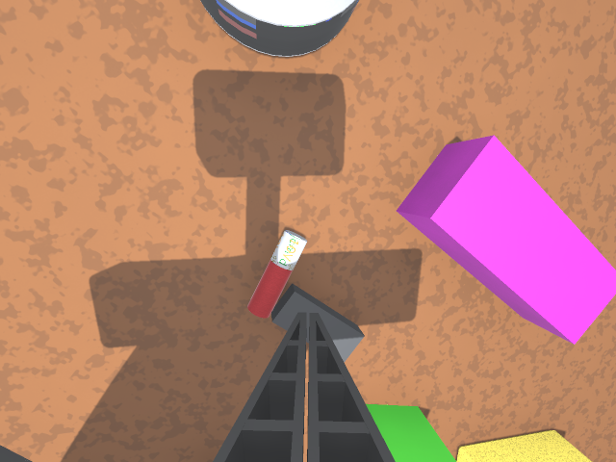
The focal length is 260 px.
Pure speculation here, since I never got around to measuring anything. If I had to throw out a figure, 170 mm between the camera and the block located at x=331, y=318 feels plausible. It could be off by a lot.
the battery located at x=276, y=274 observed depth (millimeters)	140
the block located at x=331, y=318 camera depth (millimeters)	153
